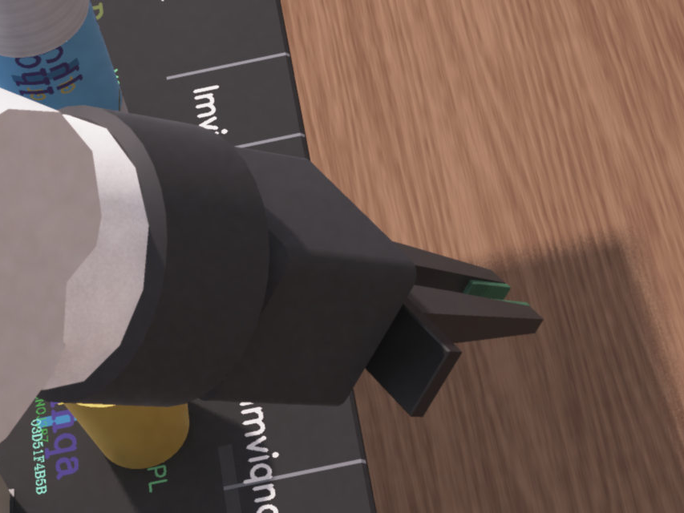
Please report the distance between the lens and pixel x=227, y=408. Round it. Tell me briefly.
101 cm or so.
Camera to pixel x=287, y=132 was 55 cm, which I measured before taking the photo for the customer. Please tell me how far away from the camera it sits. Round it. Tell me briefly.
From what you told me, 55 cm.
